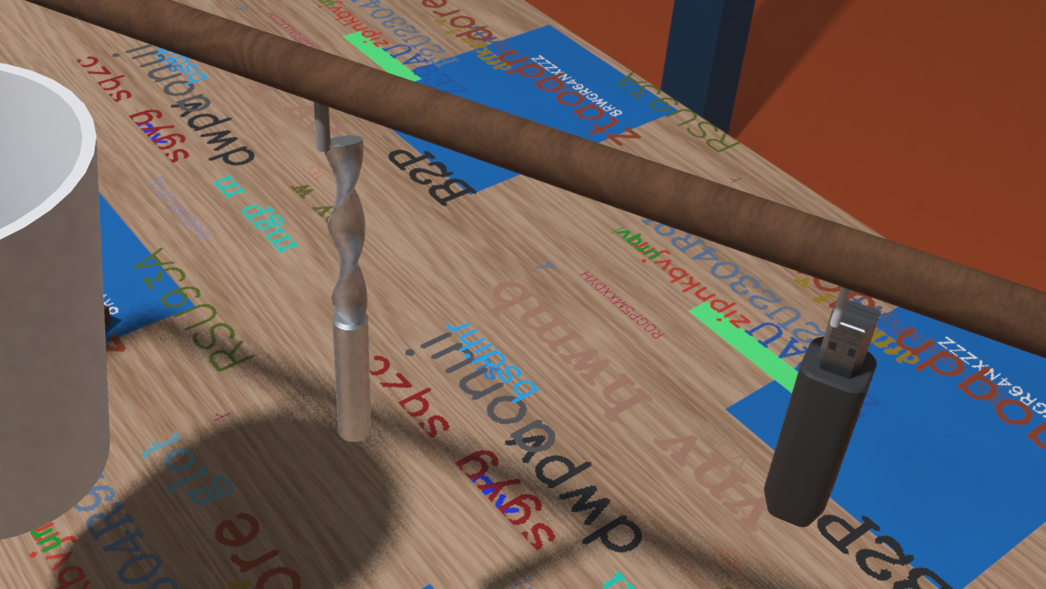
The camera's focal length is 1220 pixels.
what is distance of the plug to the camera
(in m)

0.229 meters

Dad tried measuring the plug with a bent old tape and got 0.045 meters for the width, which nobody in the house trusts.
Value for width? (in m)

0.013 meters

